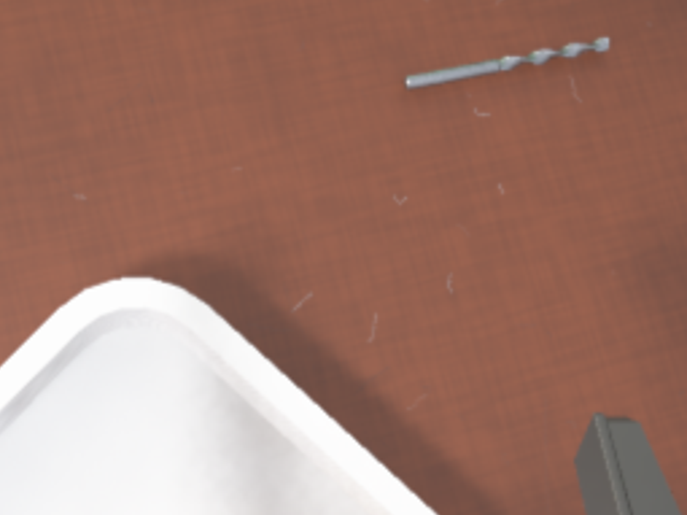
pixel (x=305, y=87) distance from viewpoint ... 28.8 cm.
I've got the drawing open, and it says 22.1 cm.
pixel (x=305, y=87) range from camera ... 22.1 cm.
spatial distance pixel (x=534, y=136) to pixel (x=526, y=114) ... 0.5 cm.
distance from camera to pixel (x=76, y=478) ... 18.8 cm.
